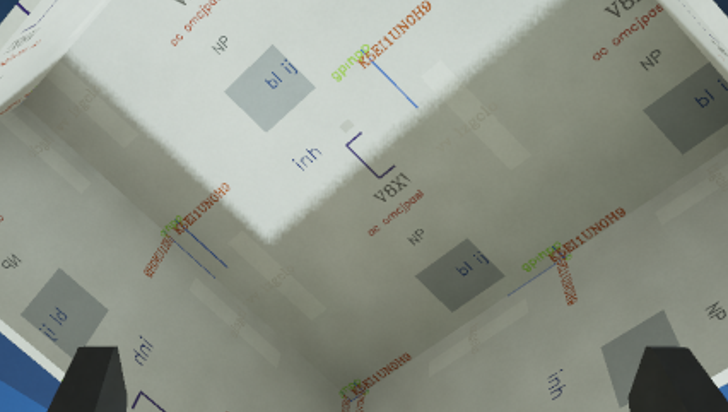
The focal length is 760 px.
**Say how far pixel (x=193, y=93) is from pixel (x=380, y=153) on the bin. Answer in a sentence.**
Pixel (x=380, y=153) on the bin and pixel (x=193, y=93) are 5.2 centimetres apart.

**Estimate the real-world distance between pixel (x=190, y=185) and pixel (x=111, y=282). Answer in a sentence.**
From pixel (x=190, y=185) to pixel (x=111, y=282) it is 3.6 centimetres.

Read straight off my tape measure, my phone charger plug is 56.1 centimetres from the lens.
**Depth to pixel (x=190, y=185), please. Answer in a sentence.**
The depth at pixel (x=190, y=185) is 21.1 centimetres.

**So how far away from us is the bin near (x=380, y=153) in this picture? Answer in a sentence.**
The camera is separated from the bin near (x=380, y=153) by 20.1 centimetres.

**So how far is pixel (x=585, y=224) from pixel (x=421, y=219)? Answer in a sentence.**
A string stretched from pixel (x=585, y=224) to pixel (x=421, y=219) would measure 4.2 centimetres.

